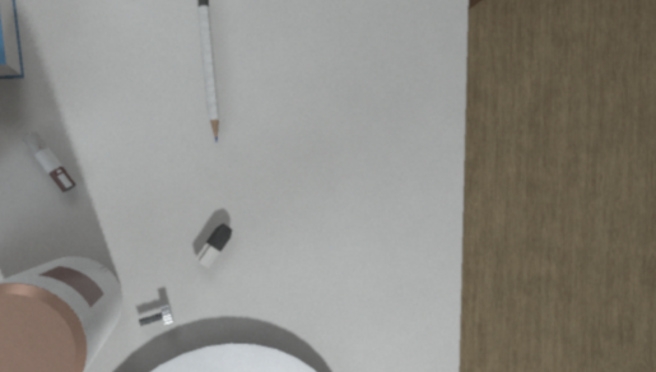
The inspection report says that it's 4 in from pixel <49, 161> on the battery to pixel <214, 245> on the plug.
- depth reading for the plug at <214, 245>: 10.2 in
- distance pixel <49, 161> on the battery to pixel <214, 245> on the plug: 4 in
